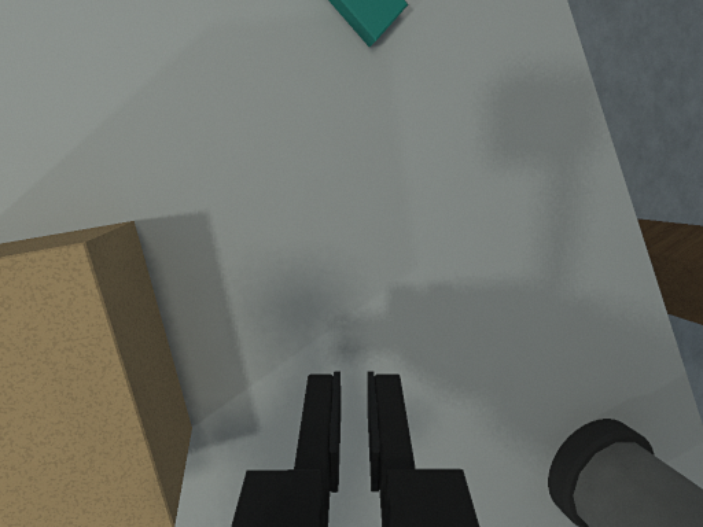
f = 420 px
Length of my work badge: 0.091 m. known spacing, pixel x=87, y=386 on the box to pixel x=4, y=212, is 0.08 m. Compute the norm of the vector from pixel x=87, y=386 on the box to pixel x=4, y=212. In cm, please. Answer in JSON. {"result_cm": 8}
